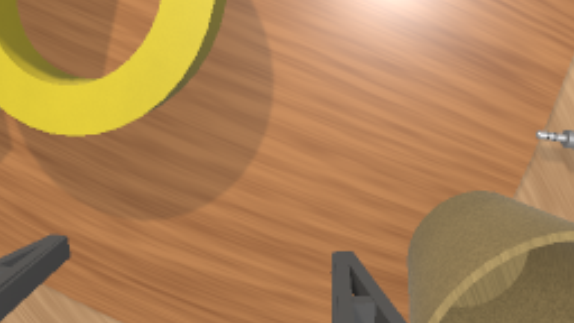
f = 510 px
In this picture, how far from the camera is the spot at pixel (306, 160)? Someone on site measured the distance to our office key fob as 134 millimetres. 200 millimetres
